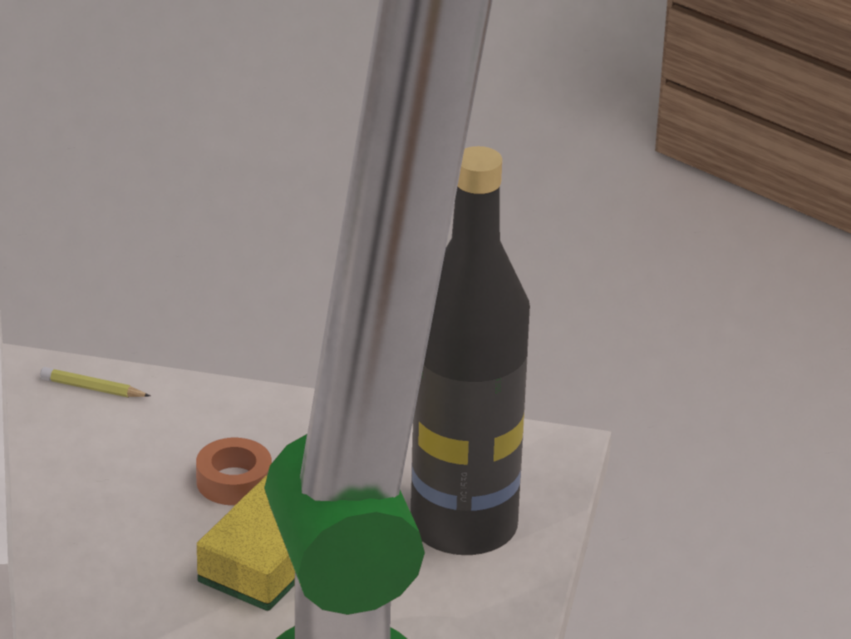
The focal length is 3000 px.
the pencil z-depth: 2.21 m
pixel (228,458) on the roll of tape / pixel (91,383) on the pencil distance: 0.14 m
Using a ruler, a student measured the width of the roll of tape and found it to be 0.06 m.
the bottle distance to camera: 2.13 m
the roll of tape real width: 0.06 m
